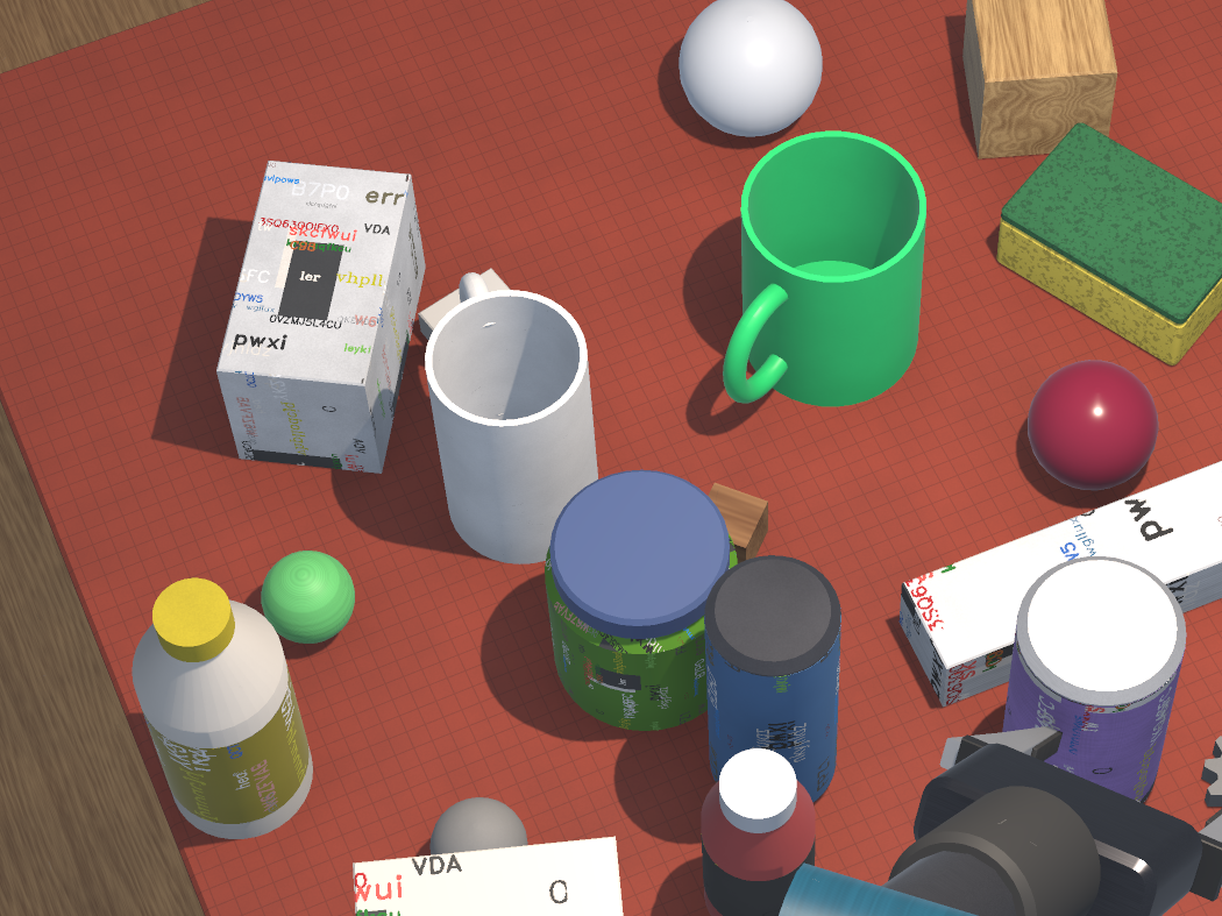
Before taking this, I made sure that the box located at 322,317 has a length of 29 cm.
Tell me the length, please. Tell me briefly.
It's 29 cm long.
